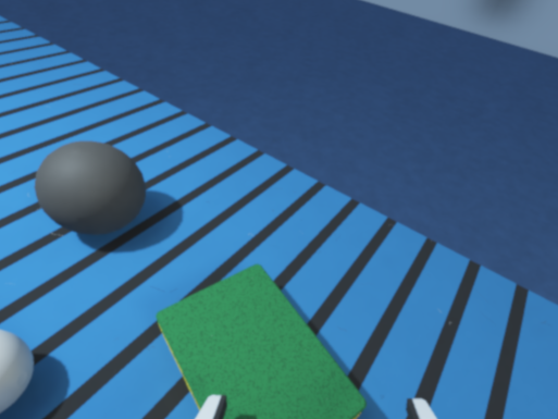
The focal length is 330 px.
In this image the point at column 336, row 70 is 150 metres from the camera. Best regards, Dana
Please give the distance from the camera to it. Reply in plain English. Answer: 150 metres can't be right. It looks like about 2.447 metres.
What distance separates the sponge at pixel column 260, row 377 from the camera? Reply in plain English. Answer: Estimated at 0.165 metres.
